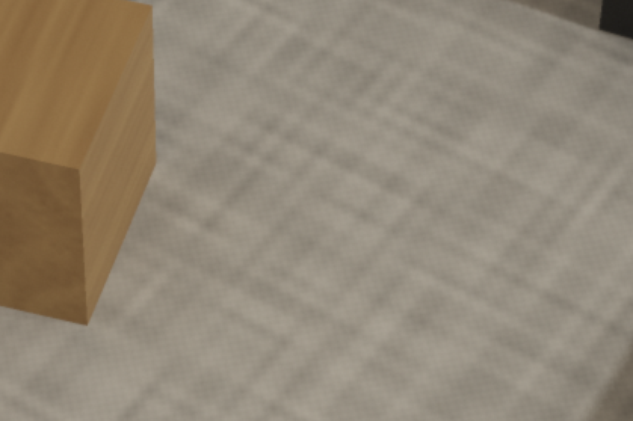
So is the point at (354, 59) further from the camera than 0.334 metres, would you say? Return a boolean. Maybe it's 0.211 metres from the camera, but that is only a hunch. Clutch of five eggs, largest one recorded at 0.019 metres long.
True.
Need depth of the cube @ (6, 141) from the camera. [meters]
0.52 metres.
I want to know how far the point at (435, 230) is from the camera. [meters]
0.563 metres.
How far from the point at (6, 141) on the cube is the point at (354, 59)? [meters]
0.094 metres.
